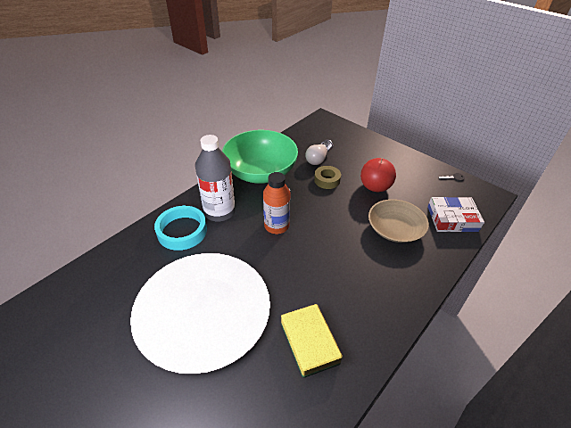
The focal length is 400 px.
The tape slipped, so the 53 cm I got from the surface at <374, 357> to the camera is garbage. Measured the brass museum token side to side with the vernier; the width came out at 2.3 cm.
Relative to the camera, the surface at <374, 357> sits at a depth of 59.1 cm.
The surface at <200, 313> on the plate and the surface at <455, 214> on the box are 50.9 cm apart.
